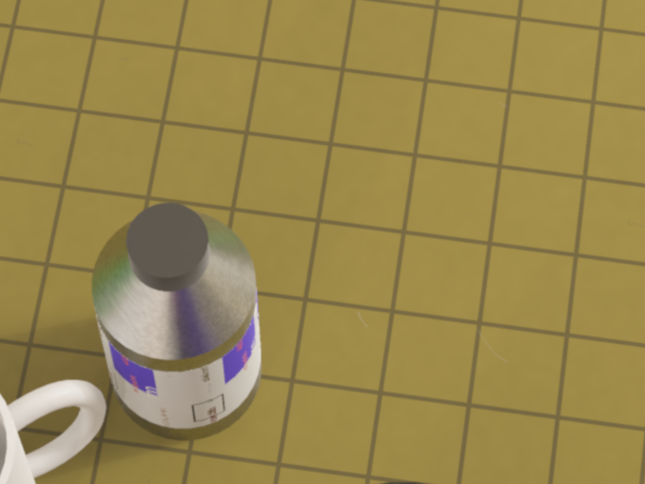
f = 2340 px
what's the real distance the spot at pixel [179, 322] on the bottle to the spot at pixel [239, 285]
about 2.8 centimeters
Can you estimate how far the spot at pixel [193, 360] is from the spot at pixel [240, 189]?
about 14.4 centimeters
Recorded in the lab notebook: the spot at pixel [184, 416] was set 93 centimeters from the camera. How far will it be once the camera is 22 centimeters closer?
71 centimeters
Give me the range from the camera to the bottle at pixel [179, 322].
about 86.5 centimeters
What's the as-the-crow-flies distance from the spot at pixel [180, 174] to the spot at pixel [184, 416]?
about 12.4 centimeters
